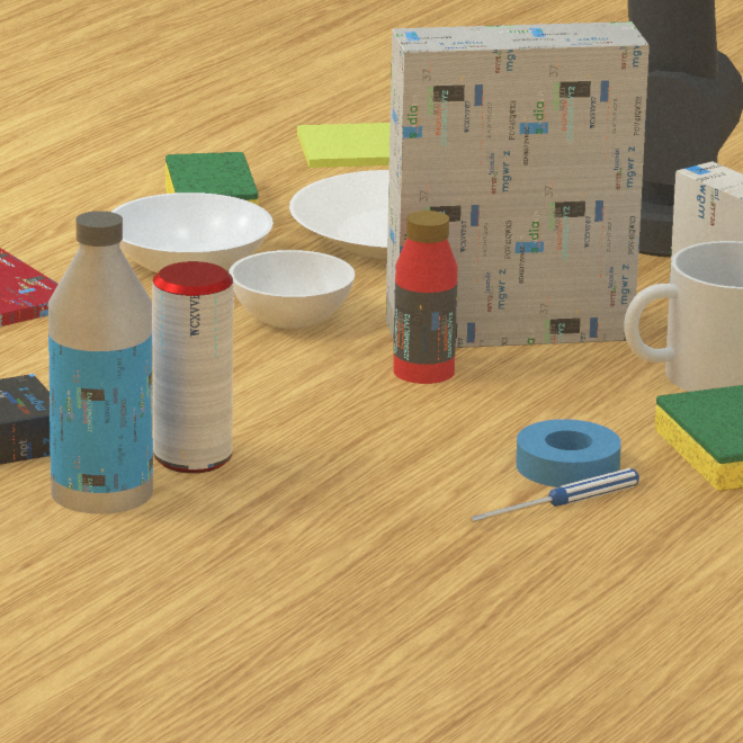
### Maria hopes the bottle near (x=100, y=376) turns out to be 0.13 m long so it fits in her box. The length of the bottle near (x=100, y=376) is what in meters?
Along its longest axis, the bottle near (x=100, y=376) measures 0.2 metres.

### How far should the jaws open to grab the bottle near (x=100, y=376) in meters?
In reality, the bottle near (x=100, y=376) is 0.07 metres wide.

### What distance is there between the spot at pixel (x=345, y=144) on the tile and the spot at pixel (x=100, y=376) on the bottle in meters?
The Euclidean distance from the spot at pixel (x=345, y=144) on the tile to the spot at pixel (x=100, y=376) on the bottle measures 0.73 metres.

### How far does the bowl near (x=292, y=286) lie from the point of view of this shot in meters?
The distance from the camera to the bowl near (x=292, y=286) is 2.54 metres.

